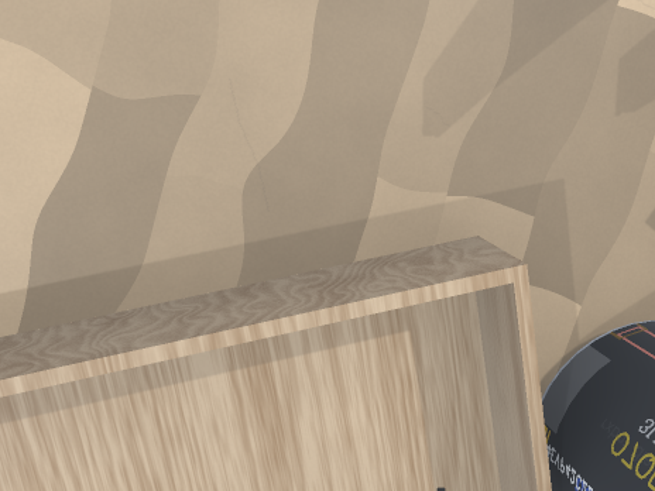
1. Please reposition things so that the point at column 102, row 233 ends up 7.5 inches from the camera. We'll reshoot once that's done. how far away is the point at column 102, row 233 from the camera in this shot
7.1 inches
